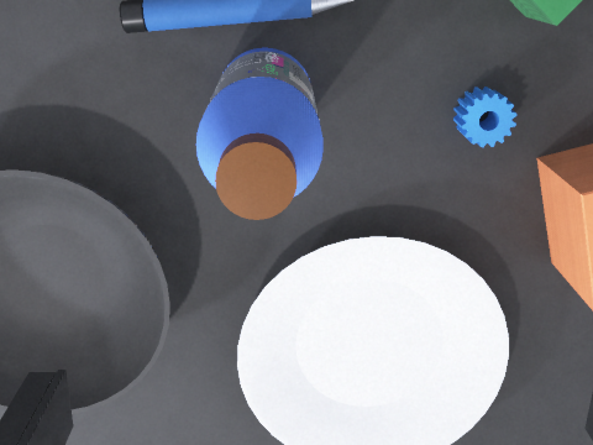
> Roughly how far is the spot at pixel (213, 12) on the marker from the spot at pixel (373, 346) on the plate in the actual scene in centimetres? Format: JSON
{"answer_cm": 23.5}
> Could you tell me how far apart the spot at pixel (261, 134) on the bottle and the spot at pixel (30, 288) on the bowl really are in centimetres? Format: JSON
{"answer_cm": 24.7}
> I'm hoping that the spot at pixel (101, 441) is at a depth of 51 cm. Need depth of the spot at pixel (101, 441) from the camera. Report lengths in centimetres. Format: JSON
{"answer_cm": 48.3}
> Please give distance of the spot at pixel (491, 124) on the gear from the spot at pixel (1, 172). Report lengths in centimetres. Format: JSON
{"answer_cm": 27.1}
